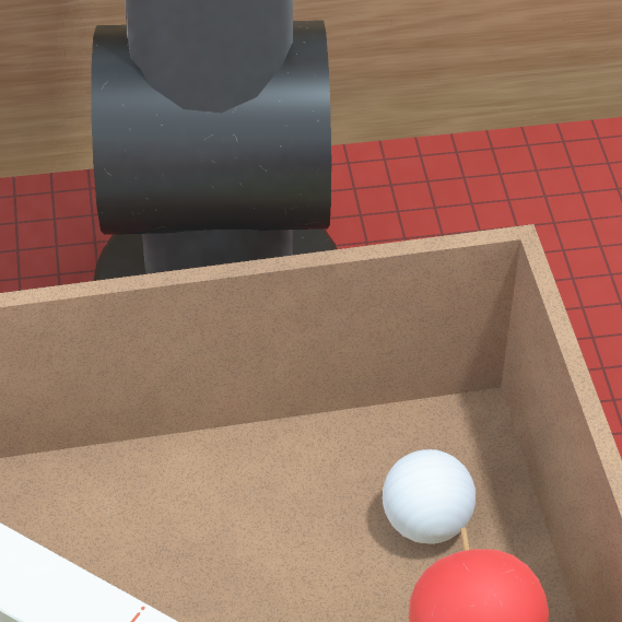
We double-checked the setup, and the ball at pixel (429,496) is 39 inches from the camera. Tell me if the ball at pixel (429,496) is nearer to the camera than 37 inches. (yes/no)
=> no
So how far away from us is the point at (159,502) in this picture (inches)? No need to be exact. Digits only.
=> 41
